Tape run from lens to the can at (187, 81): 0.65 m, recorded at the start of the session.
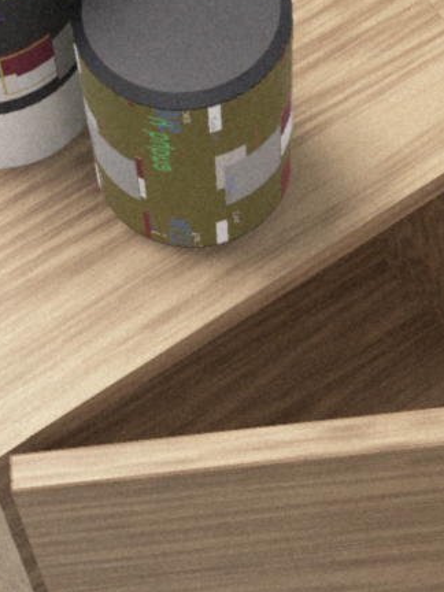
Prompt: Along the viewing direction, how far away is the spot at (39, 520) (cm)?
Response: around 73.9cm

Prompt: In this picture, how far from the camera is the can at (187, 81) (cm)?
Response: 65cm

